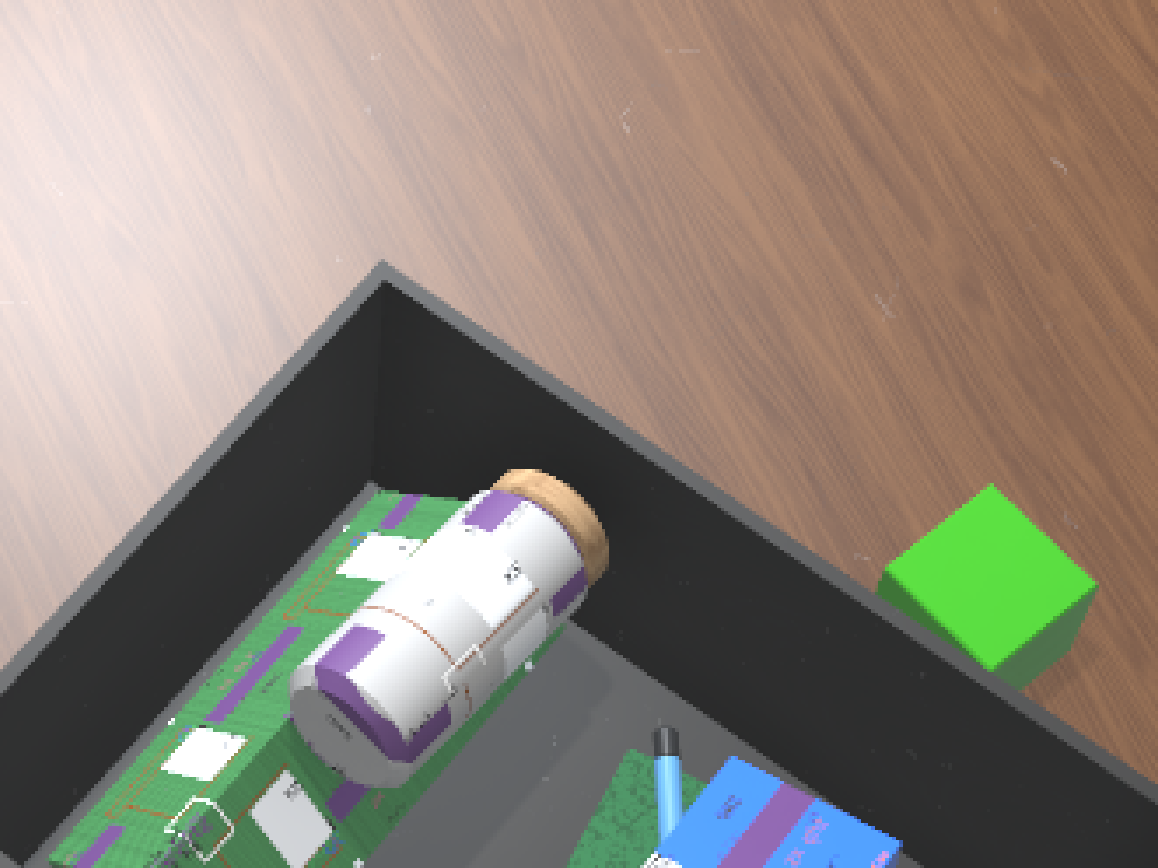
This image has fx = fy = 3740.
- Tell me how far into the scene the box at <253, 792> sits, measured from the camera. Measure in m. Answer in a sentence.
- The z-distance from the camera to the box at <253, 792> is 1.49 m.
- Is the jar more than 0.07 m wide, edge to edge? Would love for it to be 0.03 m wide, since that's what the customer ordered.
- no
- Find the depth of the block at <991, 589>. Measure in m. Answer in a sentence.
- In camera coordinates, the block at <991, 589> has a depth of 1.56 m.
